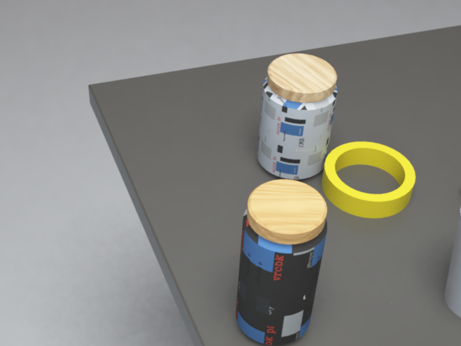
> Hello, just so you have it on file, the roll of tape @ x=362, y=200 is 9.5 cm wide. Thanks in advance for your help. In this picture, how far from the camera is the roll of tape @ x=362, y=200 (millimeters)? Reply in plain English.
The range from the camera to the roll of tape @ x=362, y=200 is 783mm.
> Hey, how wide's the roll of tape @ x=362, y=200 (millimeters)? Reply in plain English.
Measured across, the roll of tape @ x=362, y=200 comes to 95mm.
